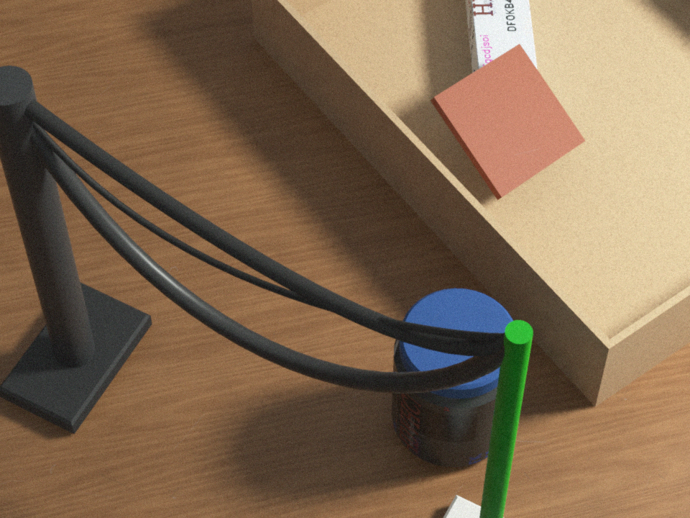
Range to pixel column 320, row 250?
124.3 centimeters

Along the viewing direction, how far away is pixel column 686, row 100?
131.3 centimeters

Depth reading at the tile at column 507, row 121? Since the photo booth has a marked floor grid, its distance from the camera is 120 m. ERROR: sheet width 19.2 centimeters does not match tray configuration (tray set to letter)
That 120 m doesn't fit this picture. I'd estimate 123.8 centimeters.

